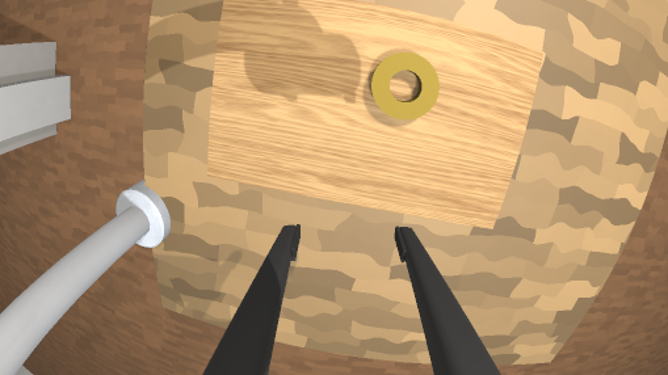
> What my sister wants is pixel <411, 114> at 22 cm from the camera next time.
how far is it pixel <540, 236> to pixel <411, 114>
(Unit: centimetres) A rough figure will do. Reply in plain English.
As the crow flies, pixel <540, 236> to pixel <411, 114> is 25 cm.
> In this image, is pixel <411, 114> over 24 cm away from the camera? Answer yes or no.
yes
